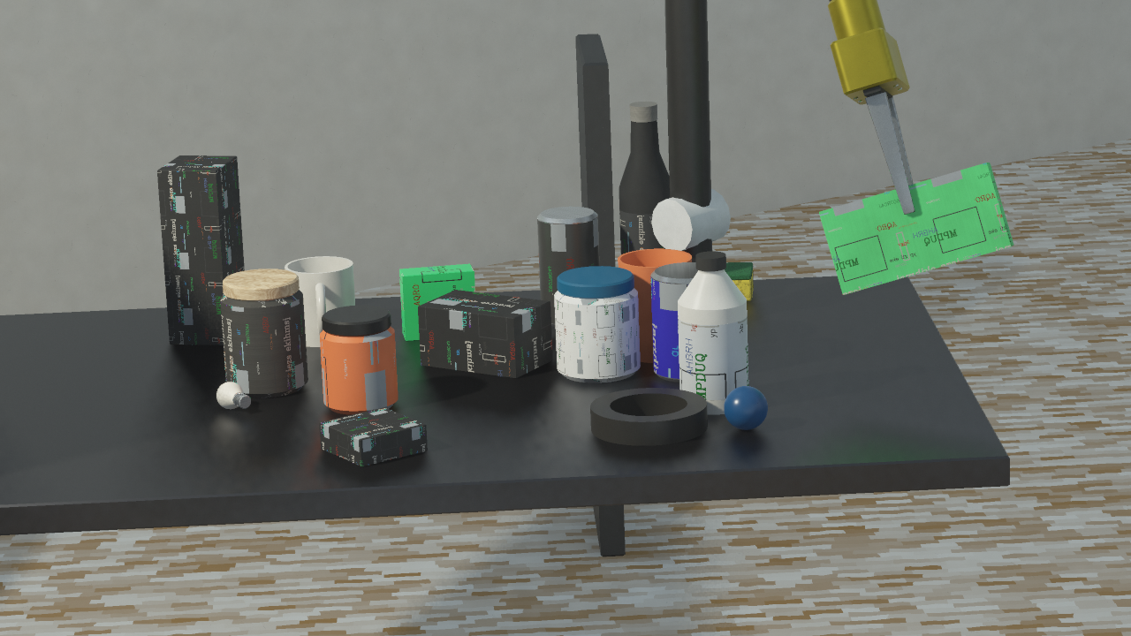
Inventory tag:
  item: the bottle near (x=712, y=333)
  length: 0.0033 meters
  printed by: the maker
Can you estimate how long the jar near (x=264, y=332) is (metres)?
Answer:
Estimated 0.13 meters.
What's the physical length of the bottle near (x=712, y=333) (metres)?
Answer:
I think there's been a mix-up: it looks like 0.16 meters, not 0.0033 meters.
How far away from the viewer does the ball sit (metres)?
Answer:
Close to 3.2 meters.
